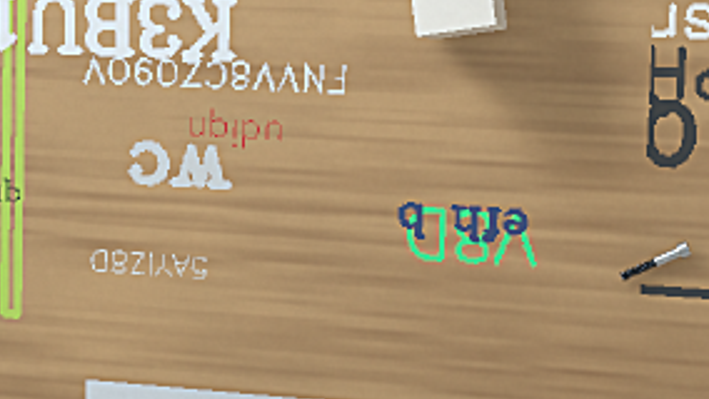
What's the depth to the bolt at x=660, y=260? 28.3 centimeters.
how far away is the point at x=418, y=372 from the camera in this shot 31.1 centimeters.
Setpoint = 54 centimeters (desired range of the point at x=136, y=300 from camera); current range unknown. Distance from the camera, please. 33.2 centimeters.
